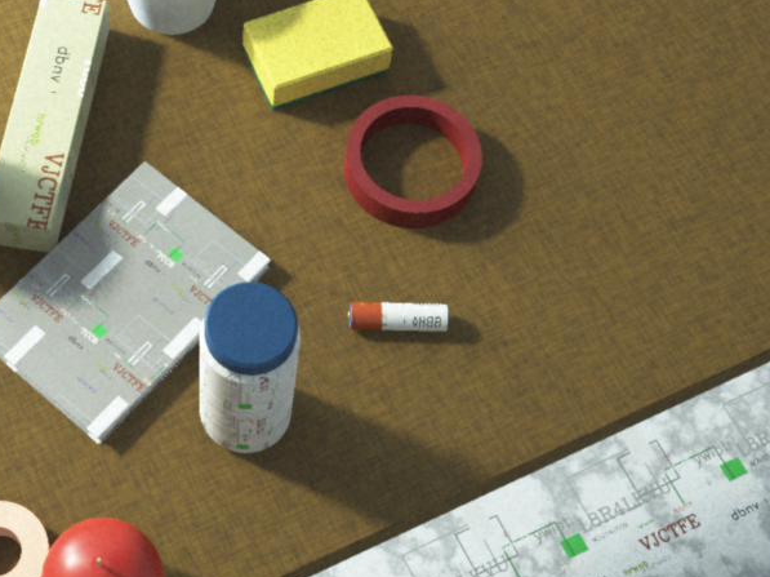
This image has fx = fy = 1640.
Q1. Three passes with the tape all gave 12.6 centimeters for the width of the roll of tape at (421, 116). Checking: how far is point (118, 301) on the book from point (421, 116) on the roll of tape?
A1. It comes to 35.4 centimeters.

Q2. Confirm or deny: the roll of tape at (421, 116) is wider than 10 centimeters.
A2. Yes

